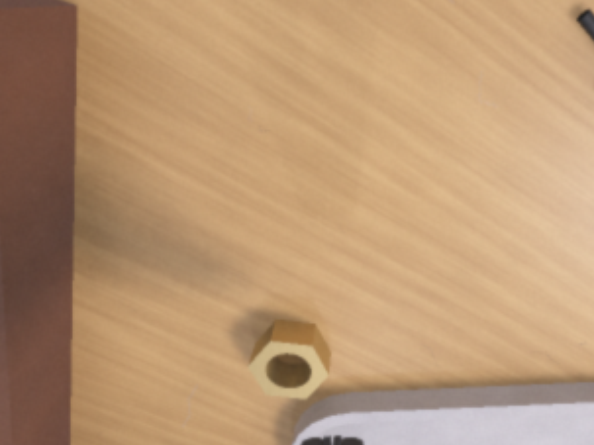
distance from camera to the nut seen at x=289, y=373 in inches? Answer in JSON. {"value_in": 7}
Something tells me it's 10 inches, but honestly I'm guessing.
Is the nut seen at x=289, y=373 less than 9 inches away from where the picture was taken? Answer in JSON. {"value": true}
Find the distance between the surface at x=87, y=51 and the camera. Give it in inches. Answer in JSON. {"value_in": 6}
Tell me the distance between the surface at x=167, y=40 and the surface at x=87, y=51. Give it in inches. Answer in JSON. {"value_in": 1}
